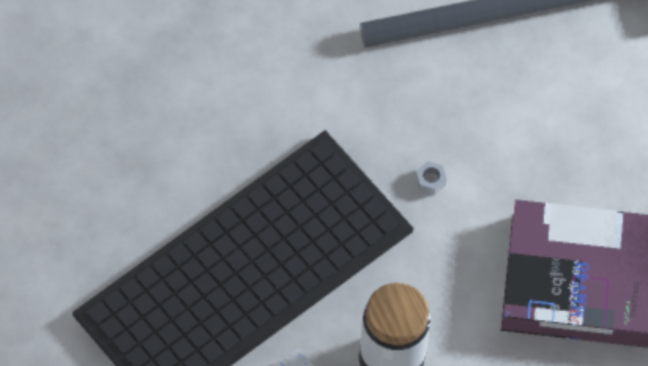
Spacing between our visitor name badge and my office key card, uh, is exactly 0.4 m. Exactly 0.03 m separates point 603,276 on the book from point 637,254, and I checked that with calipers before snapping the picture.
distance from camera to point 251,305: 2.77 m
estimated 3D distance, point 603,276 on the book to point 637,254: 0.03 m
